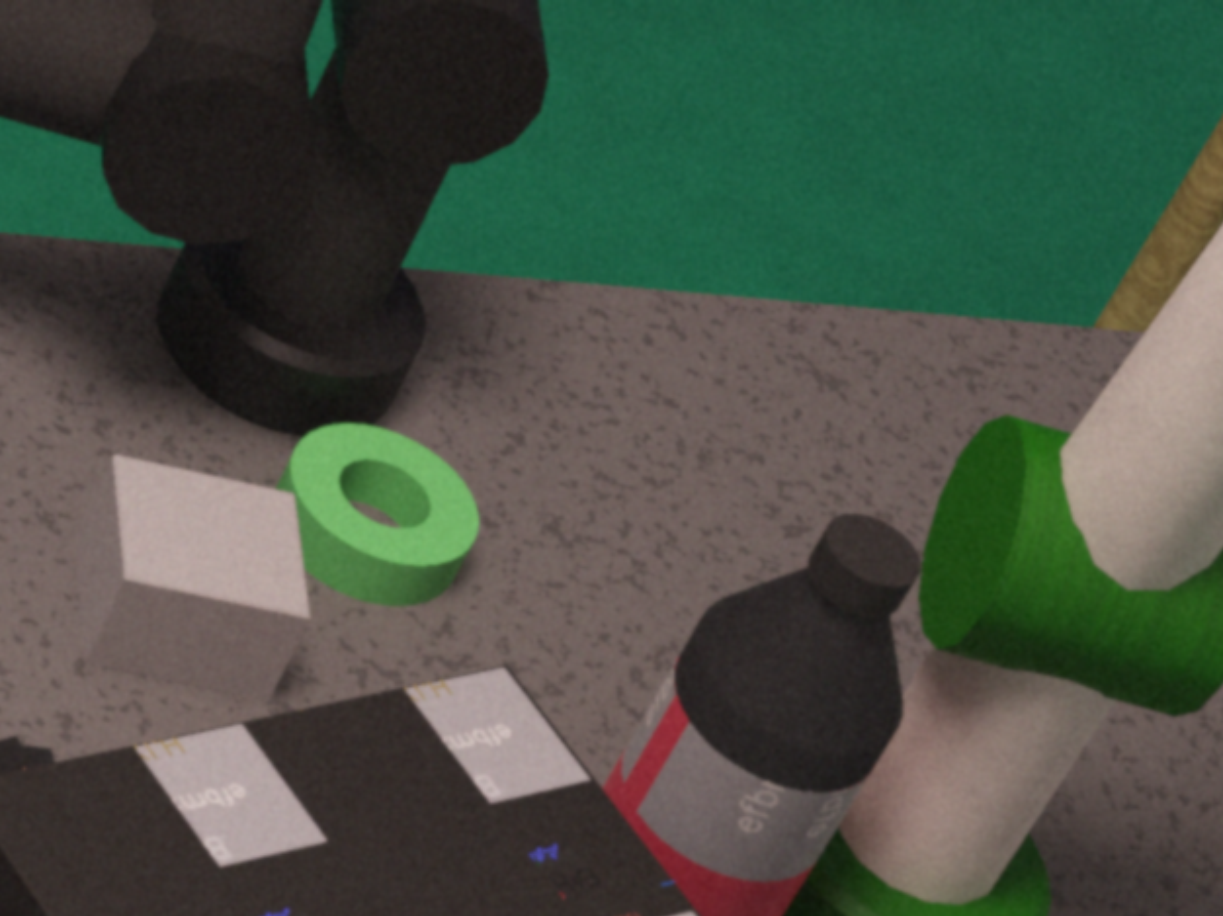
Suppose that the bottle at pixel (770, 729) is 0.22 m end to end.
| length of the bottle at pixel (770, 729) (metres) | 0.22 |
